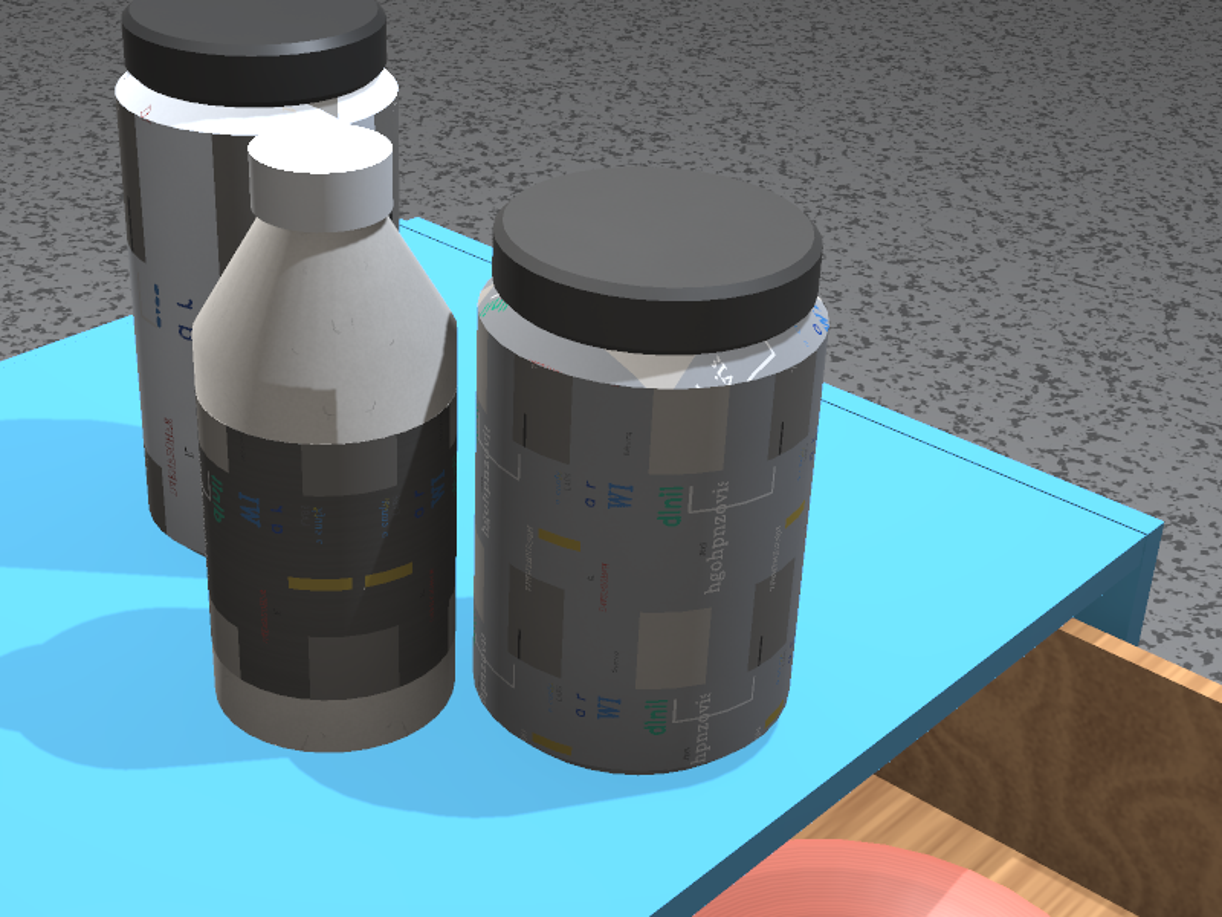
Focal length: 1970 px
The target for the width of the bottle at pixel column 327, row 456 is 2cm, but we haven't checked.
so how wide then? Around 5.6cm
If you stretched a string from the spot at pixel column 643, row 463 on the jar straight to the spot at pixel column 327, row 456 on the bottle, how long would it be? Around 6.8cm
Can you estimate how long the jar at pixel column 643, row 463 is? Around 13.7cm
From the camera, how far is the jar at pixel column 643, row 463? Around 40.6cm
